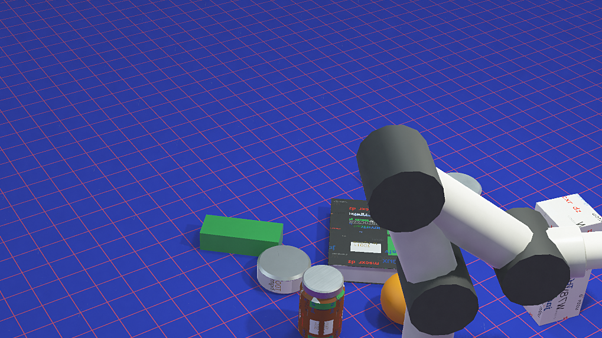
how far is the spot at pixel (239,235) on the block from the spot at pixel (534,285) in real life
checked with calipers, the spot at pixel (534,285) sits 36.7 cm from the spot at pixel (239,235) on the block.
36.7 cm
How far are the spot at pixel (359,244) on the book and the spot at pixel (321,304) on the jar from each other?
roughly 15.1 cm
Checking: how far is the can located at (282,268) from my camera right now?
roughly 104.6 cm
